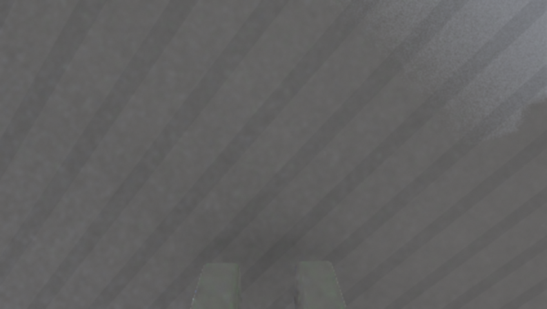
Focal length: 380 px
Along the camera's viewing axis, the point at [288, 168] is 9.3 cm out.
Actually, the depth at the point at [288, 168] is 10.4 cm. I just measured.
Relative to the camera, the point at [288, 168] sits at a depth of 10.4 cm.
